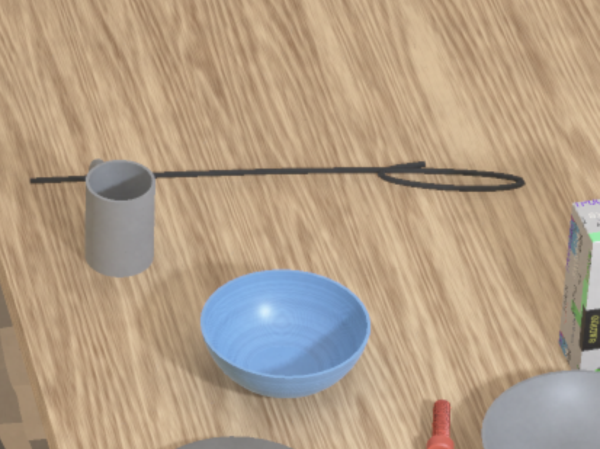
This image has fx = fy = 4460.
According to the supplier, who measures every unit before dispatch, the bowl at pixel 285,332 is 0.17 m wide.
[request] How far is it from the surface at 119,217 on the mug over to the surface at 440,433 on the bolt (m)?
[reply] 0.42 m
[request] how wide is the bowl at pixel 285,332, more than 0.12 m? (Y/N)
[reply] Y
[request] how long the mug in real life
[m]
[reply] 0.12 m end to end.
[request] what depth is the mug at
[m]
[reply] Depth: 4.64 m.
